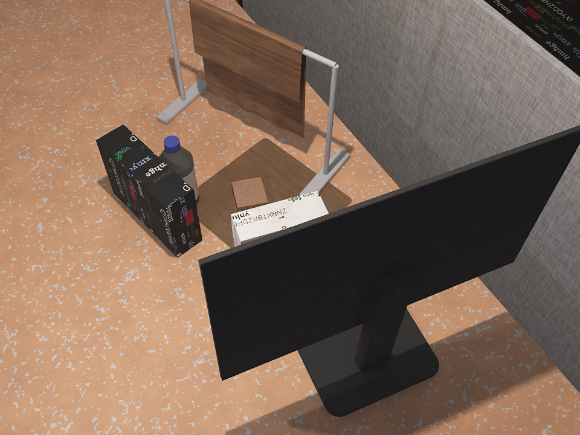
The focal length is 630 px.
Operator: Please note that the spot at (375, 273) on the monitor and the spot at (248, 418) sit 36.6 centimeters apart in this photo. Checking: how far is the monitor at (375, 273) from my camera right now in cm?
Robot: 88.3 centimeters
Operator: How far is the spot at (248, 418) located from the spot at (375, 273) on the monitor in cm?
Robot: 36.6 centimeters
